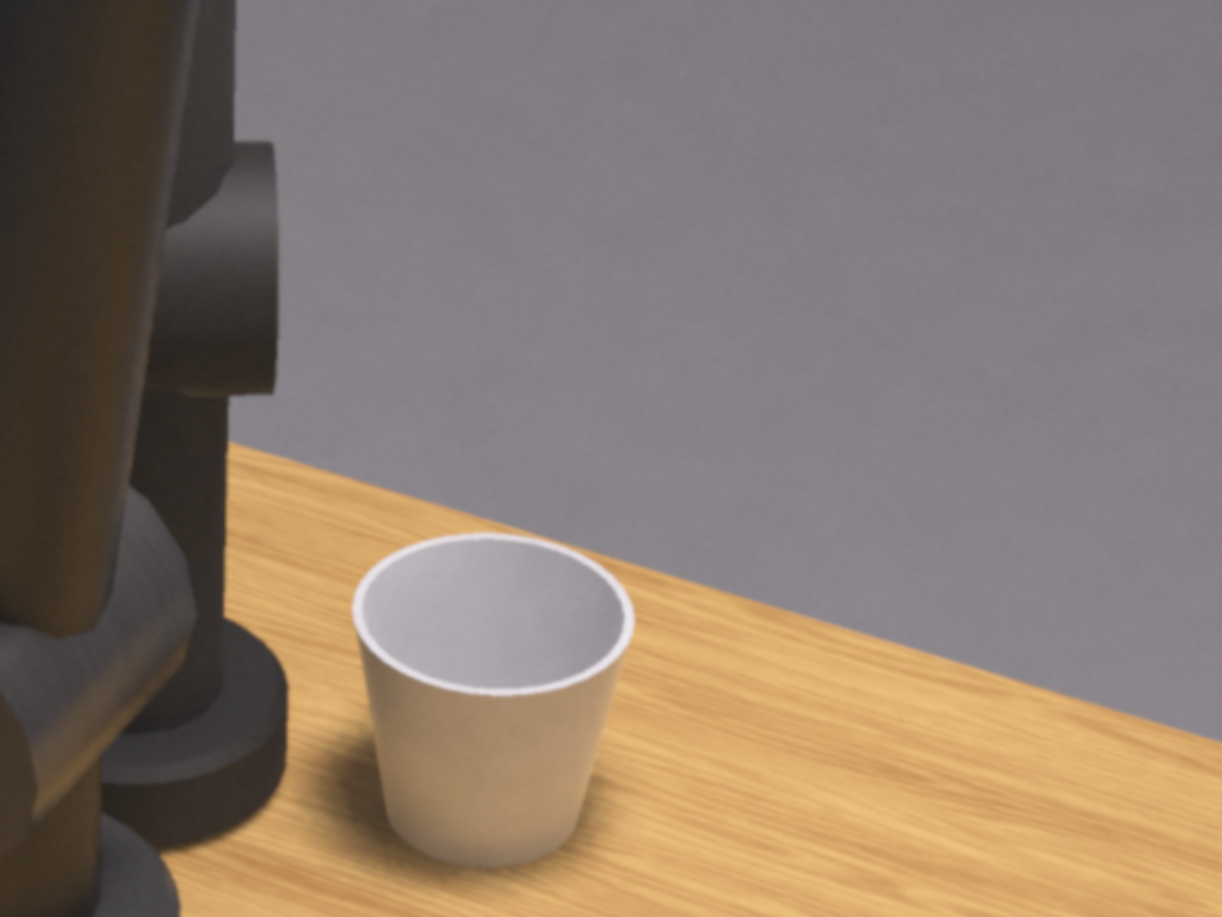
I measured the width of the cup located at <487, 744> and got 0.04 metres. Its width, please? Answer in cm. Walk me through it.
Real size ≈ 4.0 cm (as stated)
So the width is 4.0 cm.
